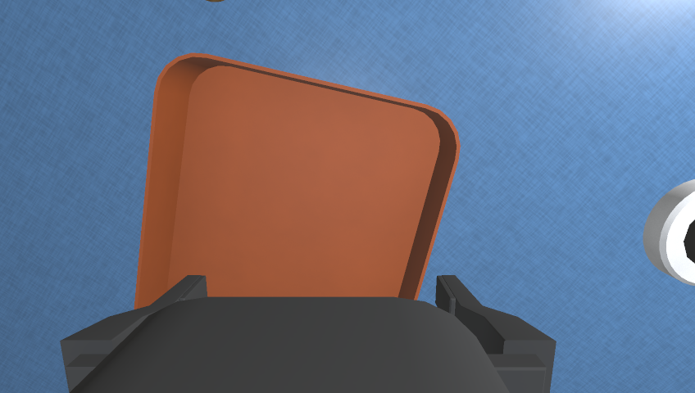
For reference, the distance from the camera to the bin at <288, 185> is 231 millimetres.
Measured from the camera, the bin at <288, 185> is 231 millimetres away.
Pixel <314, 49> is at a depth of 214 millimetres.
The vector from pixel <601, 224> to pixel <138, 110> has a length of 304 millimetres.
